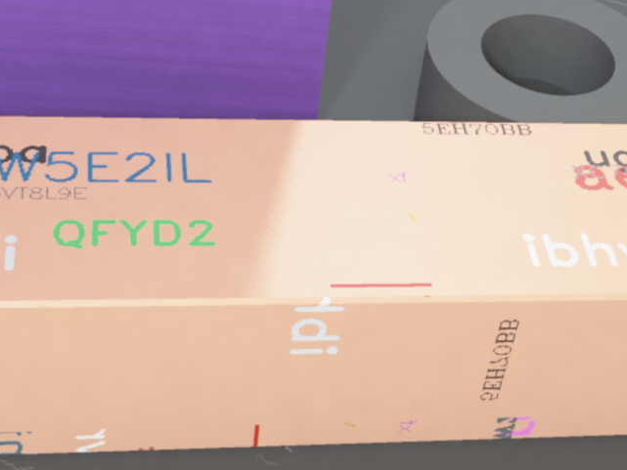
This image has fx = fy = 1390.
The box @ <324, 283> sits 23.4 cm from the camera.
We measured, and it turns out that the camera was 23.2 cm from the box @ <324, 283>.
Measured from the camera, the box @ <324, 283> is 23.2 cm away.
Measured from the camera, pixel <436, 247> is 24.1 cm away.
